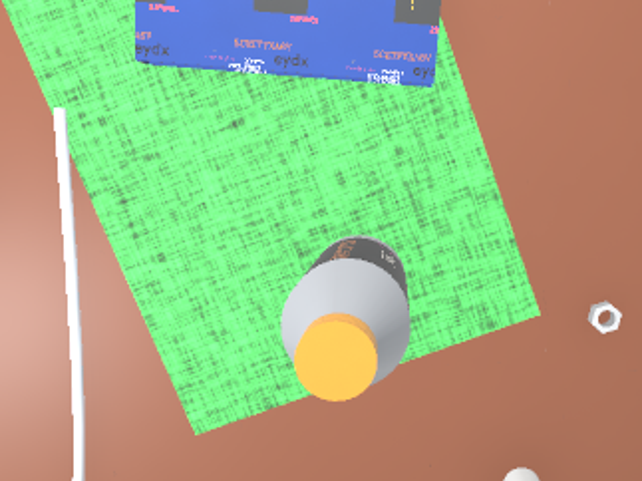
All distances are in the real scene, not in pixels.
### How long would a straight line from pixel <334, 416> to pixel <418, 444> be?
Around 5.6 cm, point to point.

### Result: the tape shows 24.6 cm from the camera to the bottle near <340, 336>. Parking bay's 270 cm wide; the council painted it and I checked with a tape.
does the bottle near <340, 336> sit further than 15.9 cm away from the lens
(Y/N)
Y

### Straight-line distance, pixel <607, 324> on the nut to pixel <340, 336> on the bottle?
I get 23.3 cm.

